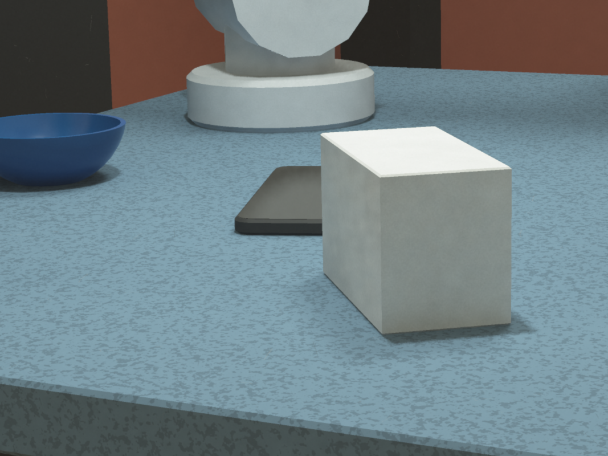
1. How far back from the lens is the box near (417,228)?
The camera sees the box near (417,228) at a depth of 66.1 cm.
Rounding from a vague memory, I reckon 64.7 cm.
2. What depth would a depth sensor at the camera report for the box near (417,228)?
The range from the camera to the box near (417,228) is 66.1 cm.
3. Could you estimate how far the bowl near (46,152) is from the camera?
The camera sees the bowl near (46,152) at a depth of 95 cm.
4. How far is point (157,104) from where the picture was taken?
In camera coordinates, point (157,104) has a depth of 127.9 cm.
